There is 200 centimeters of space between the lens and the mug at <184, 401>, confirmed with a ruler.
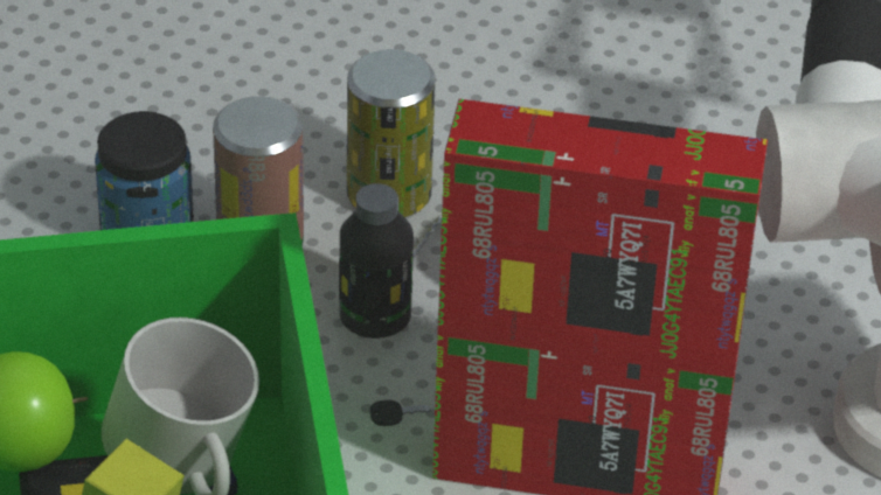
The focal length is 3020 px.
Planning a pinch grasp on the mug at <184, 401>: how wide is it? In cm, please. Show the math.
Depth ≈ 200.0 cm (your figure)
Edge pixels: (114, 384), (243, 426)
Apparent size = sqrt((243 - 114)^2 + (426 - 384)^2) = 136 px
True size = depth * apparent size / focal length = 200.0 * 136 / 3020 = 9.0 cm
